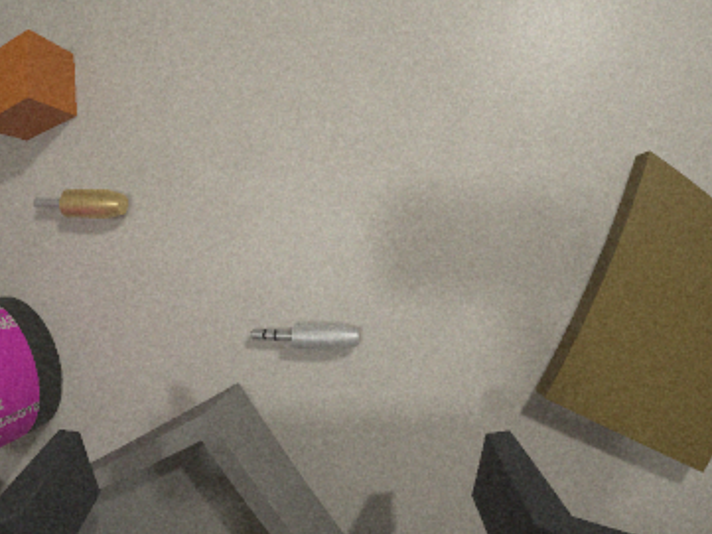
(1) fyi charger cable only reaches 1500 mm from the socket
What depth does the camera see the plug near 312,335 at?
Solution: Roughly 132 mm.
